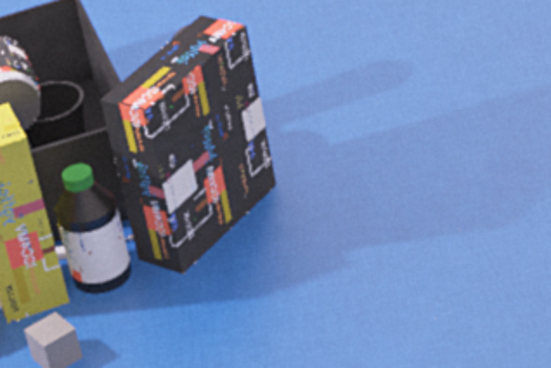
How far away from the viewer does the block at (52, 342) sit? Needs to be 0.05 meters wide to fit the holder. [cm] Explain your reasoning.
Real size ≈ 5.3 cm
Opposite edges: (31, 356), (75, 331)
Size in the image = sqrt((75 - 31)^2 + (356 - 331)^2) = 51 px
Focal length ≈ 2210 px
Depth = focal length * real size / size in the image = 2210 * 5.3 / 51 = 229.7 cm
